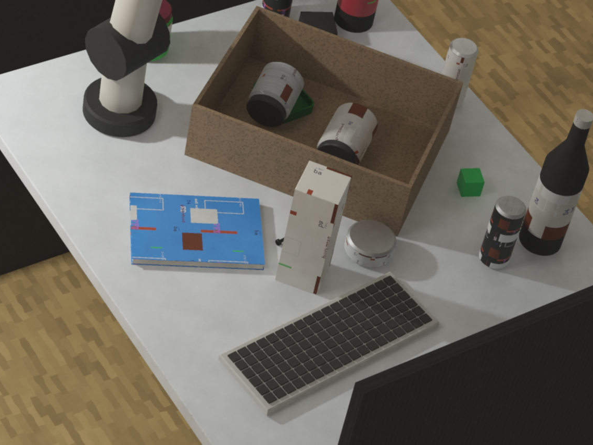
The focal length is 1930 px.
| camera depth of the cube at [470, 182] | 3.4 m |
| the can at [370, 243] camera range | 3.2 m |
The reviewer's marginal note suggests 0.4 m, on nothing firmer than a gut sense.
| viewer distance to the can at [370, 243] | 3.2 m |
